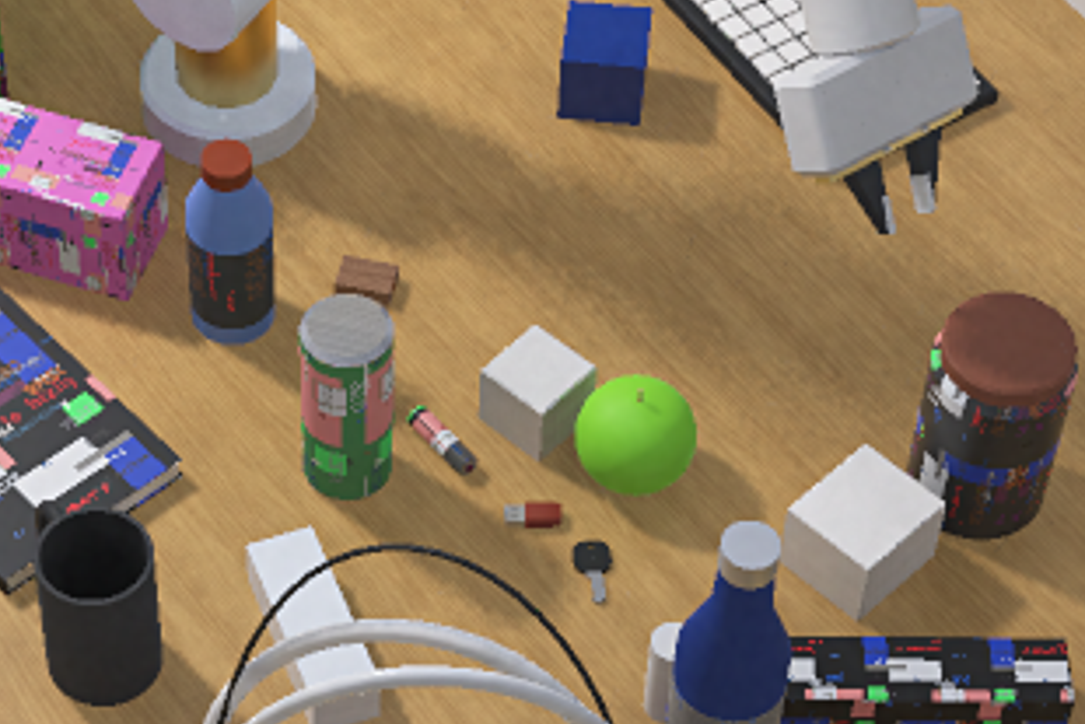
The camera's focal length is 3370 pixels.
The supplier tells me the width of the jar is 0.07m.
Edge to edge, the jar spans 0.07m.
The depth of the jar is 1.65m.
